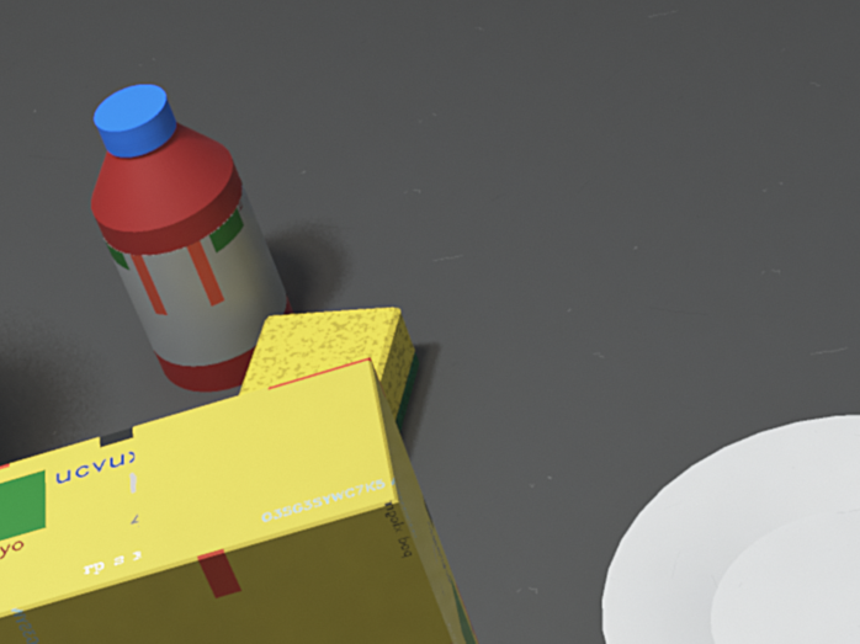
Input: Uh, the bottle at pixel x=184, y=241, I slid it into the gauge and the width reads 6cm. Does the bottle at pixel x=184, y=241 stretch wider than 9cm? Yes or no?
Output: No.
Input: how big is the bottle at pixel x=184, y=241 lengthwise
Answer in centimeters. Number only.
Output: 13
